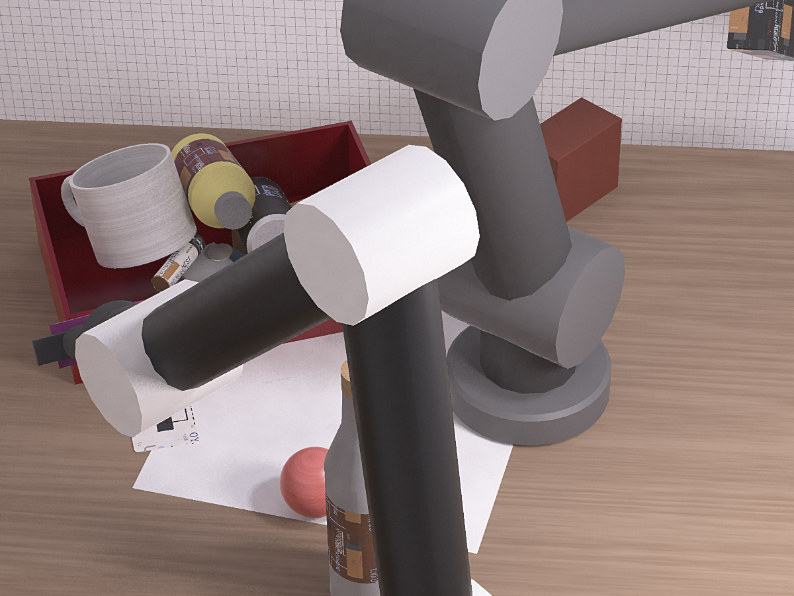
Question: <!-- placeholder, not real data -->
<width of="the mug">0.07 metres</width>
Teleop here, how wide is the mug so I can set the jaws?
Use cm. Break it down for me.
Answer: Distance ≈ 197.5 cm
Edges: (79, 224), (182, 189)
Size in pixels = √((182 − 79)² + (224 − 189)²) = 109 px
Focal length ≈ 2280 px
Real size = distance × size in pixels / focal length = 197.5 × 109 / 2280 = 9.4 cm
